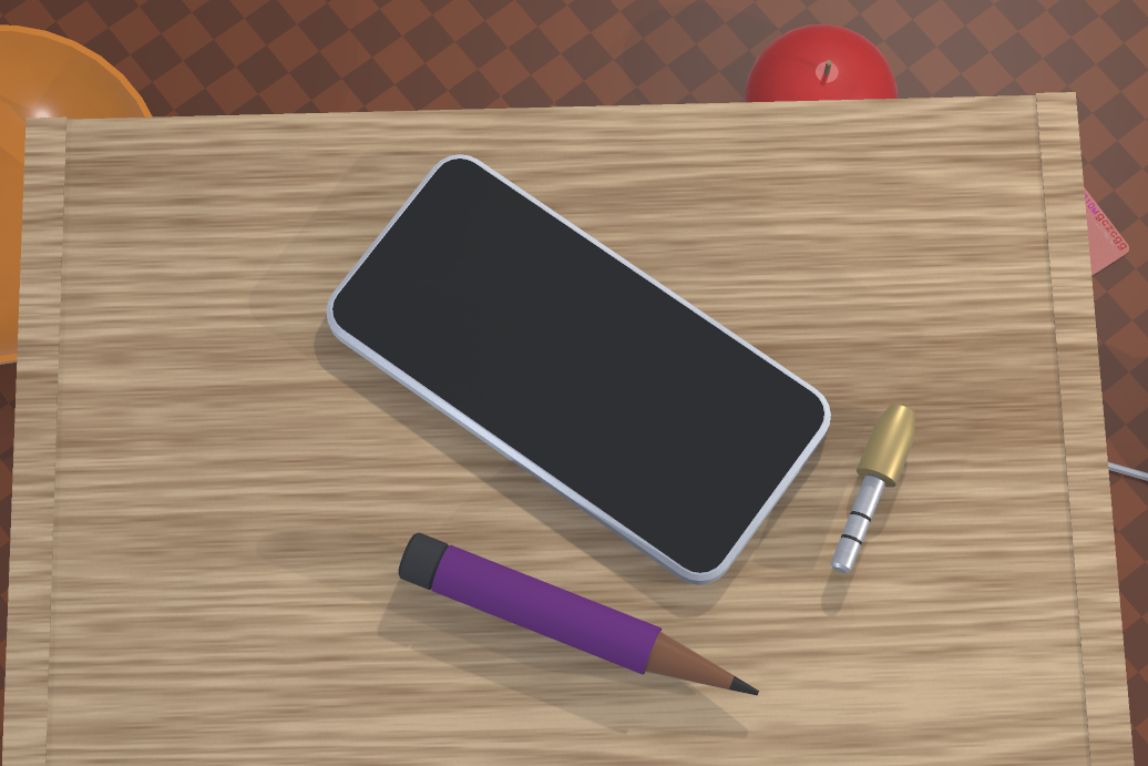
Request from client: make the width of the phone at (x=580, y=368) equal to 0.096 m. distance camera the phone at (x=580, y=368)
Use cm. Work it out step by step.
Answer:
Physical span ≈ 7.0 cm
Endpoints: (511, 461), (643, 272)
Apparent span = √((643 − 511)² + (461 − 272)²) = 231 px
Focal length ≈ 2500 px
Depth = focal length × physical span / apparent span = 2500 × 7.0 / 231 = 75.8 cm
